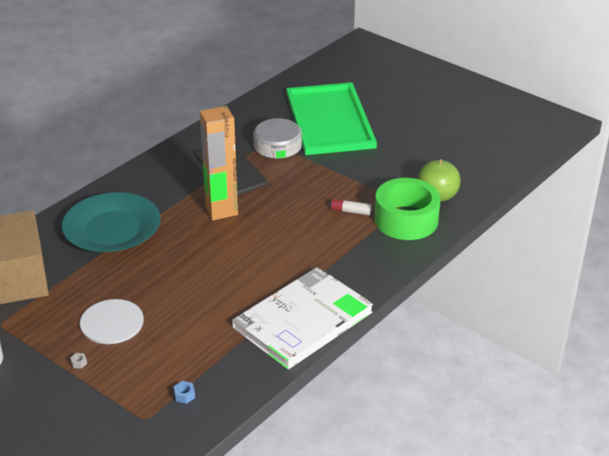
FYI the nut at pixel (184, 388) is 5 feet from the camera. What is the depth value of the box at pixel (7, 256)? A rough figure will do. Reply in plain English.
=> The box at pixel (7, 256) has a depth from the camera of 5 feet.
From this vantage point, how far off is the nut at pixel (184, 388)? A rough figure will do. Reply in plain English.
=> The camera is separated from the nut at pixel (184, 388) by 5 feet.
